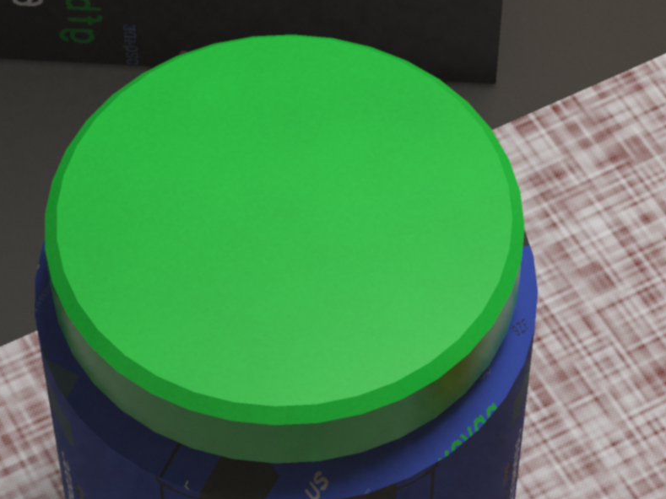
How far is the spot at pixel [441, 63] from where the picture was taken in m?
0.567 metres
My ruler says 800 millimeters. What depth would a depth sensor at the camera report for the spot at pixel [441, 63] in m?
0.8 metres
